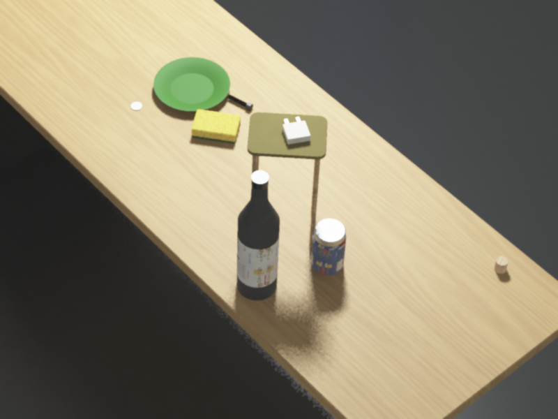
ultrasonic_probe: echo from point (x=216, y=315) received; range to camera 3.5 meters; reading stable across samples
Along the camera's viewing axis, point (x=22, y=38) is 3.2 meters out.
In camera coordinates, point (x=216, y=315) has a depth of 3.5 meters.
